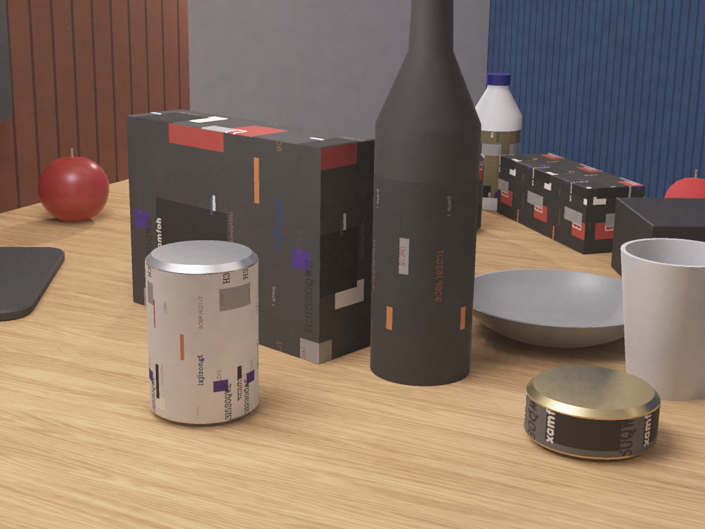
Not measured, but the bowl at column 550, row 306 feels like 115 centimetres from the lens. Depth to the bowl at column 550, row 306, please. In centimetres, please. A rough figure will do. 98 centimetres
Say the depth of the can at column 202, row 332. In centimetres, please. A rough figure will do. 71 centimetres
